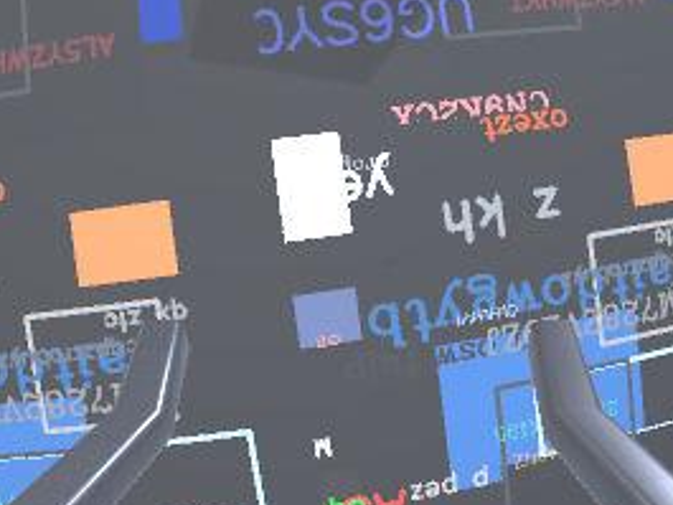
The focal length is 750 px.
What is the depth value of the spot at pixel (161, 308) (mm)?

~199 mm

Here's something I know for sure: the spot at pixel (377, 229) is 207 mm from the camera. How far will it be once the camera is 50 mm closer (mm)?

157 mm

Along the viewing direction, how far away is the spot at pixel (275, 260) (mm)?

~204 mm

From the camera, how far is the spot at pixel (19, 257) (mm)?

~196 mm

